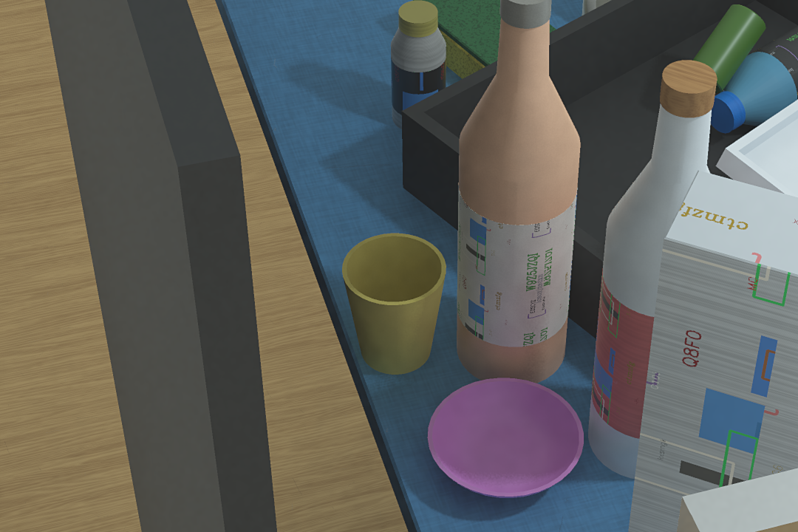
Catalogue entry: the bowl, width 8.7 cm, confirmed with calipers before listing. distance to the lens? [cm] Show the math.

Real size ≈ 8.7 cm, as given
Endpoints: (428, 437), (583, 437)
Size in the image = 583 - 428 = 155 px
Focal length ≈ 1780 px
Depth = focal length * real size / size in the image = 1780 * 8.7 / 155 = 99.9 cm
